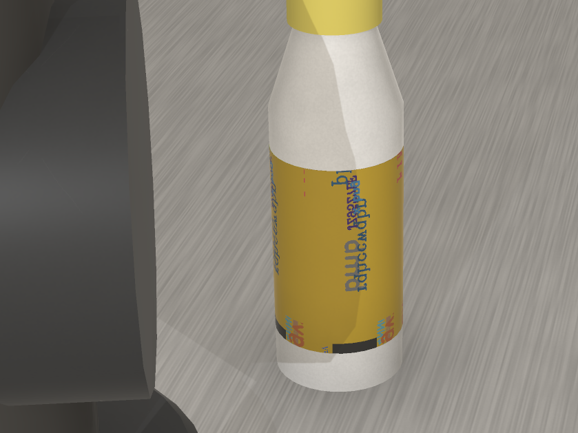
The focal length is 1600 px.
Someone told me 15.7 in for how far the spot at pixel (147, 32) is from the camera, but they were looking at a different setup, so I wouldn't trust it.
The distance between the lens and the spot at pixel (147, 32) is 33.9 in.
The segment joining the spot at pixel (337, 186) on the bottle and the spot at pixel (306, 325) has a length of 2.1 in.
